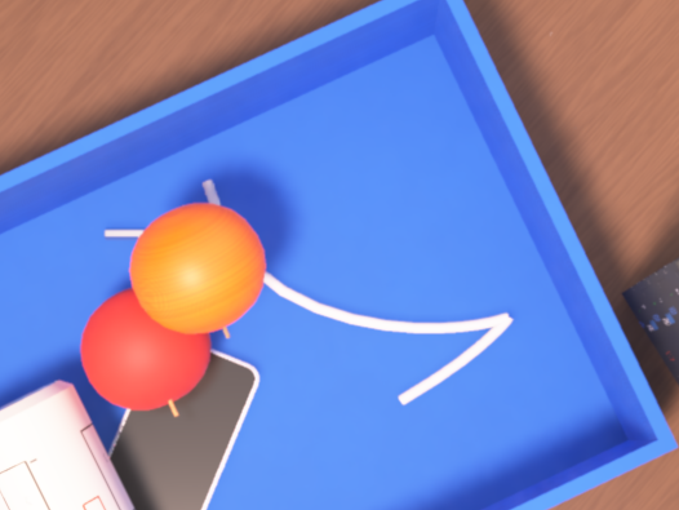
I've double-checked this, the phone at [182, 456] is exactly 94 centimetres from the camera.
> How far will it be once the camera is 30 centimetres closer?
64 centimetres.
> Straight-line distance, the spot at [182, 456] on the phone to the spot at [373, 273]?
13.7 centimetres.
